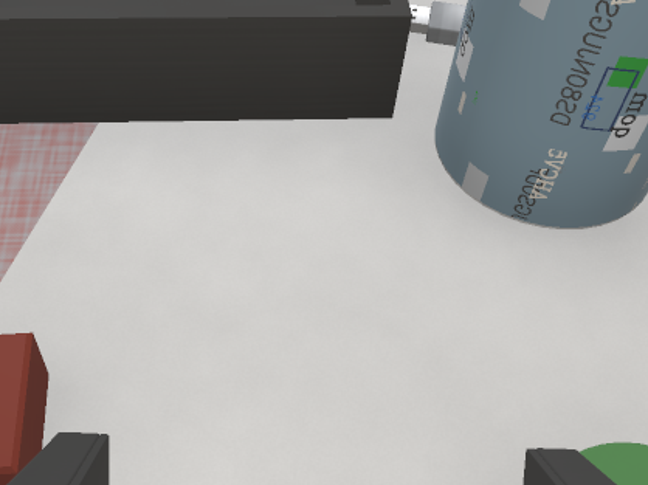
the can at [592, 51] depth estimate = 20.8 cm
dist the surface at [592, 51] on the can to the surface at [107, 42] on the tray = 14.5 cm
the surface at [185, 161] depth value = 27 cm
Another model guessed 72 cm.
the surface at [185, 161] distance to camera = 27 cm
